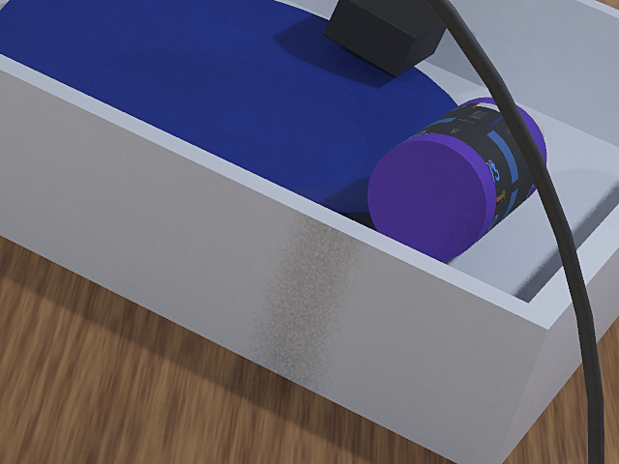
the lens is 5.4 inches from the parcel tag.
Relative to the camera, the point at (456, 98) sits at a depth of 47 inches.
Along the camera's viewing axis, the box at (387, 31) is 44.4 inches out.
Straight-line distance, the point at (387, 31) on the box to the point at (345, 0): 1.1 inches.
